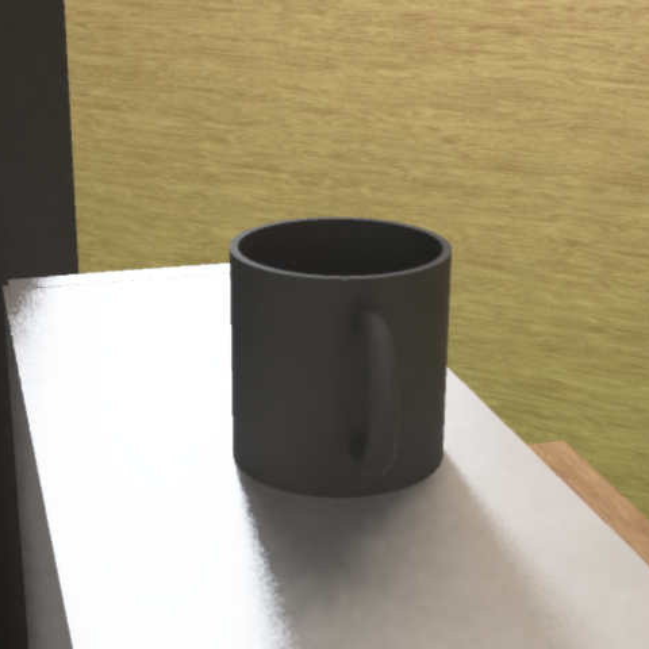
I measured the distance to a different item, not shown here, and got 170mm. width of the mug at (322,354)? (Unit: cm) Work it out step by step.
Distance ≈ 49.2 cm
Endpoints: (231, 356), (446, 356)
Size in pixels = 446 - 231 = 215 px
Focal length ≈ 1360 px
Physical size = distance * size in pixels / focal length = 49.2 * 215 / 1360 = 7.8 cm
